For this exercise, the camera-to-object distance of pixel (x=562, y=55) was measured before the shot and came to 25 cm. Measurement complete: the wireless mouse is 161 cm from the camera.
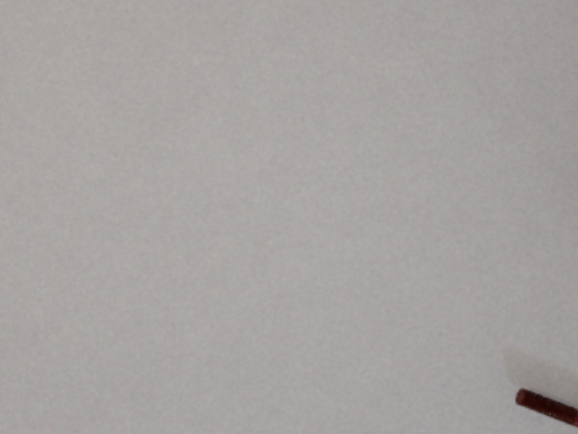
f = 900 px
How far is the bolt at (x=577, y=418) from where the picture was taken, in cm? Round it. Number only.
26
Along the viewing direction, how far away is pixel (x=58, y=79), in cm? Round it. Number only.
25
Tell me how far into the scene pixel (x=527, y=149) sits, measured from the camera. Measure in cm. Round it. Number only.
25
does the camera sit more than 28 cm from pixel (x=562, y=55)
no
